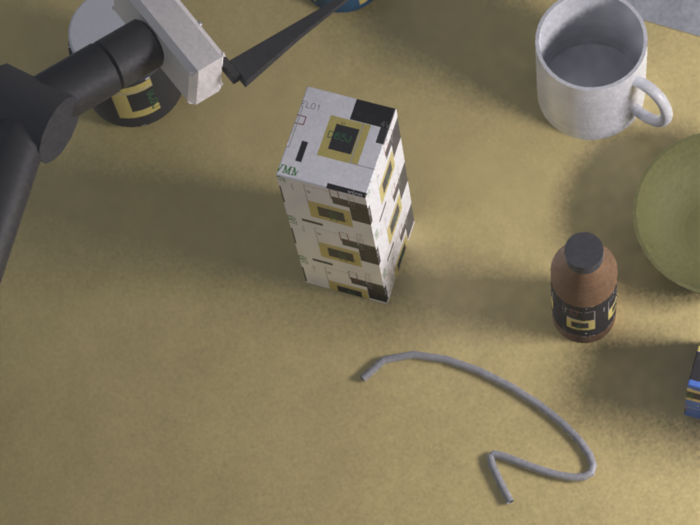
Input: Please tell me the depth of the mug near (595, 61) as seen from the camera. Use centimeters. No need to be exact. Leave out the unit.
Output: 214
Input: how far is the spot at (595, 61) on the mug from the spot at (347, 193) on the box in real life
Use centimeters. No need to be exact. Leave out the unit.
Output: 36
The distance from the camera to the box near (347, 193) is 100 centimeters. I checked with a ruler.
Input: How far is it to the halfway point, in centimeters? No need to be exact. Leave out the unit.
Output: 50
